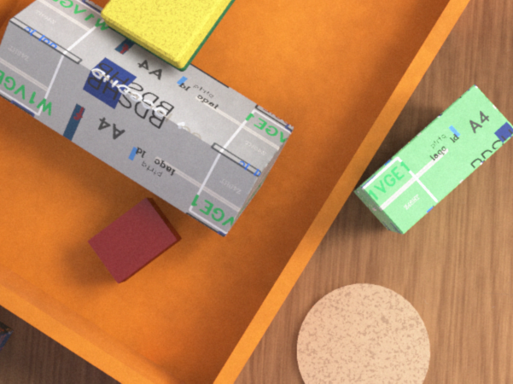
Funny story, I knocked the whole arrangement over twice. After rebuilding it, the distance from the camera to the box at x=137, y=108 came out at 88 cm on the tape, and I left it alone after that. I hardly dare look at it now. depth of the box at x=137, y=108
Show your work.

Depth ≈ 88.0 cm (your figure)
No estimate is needed, so the answer is 88.0 cm.
